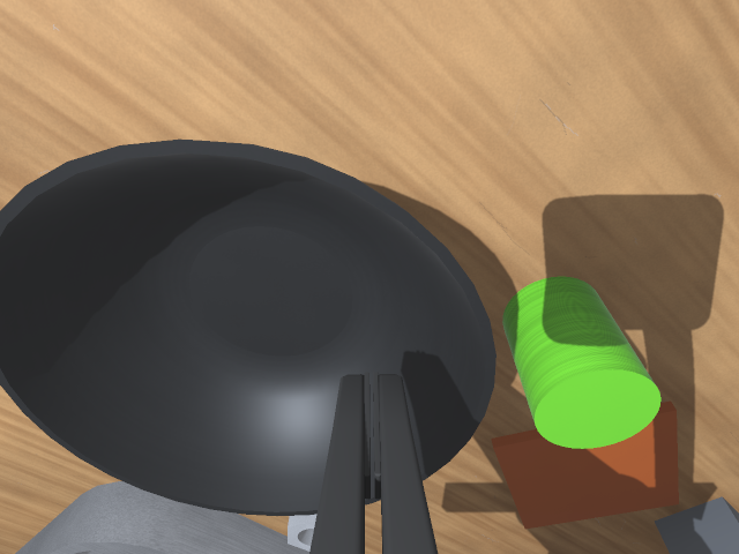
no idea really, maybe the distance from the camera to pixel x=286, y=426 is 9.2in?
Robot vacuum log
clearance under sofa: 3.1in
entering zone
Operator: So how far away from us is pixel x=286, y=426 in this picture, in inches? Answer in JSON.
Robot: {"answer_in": 7.8}
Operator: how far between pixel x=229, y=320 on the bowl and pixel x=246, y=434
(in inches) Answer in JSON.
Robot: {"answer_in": 2}
